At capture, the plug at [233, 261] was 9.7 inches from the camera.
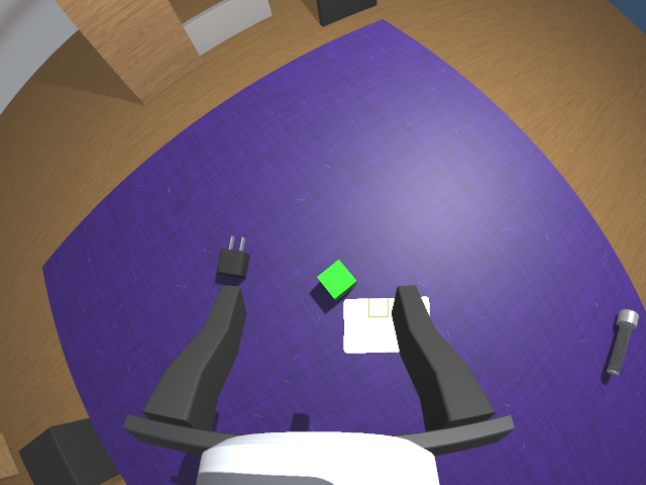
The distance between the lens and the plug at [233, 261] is 9.7 inches.
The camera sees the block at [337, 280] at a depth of 9 inches.
